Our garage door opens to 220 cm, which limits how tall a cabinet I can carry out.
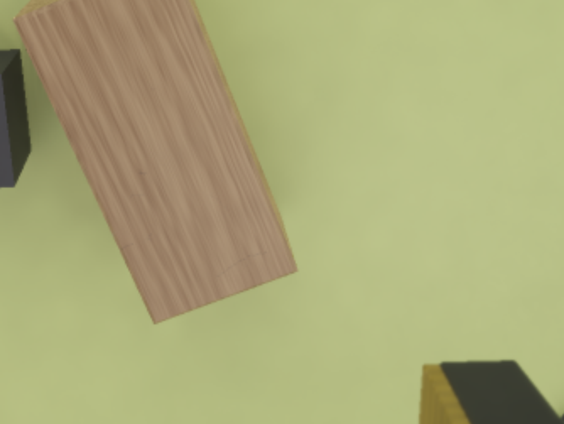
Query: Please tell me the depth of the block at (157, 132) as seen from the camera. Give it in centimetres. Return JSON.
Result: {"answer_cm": 21.4}
